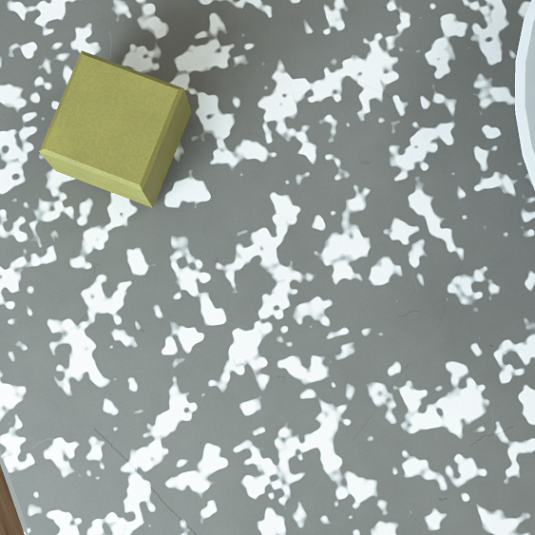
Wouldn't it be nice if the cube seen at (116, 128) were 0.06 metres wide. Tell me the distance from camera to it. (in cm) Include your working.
Real size ≈ 4.3 cm
Endpoints: (59, 105), (175, 151)
Apparent size = √((175 - 59)² + (151 - 105)²) = 125 px
Focal length ≈ 1480 px
Distance from the camera = focal length × real size / apparent size = 1480 × 4.3 / 125 = 50.9 cm
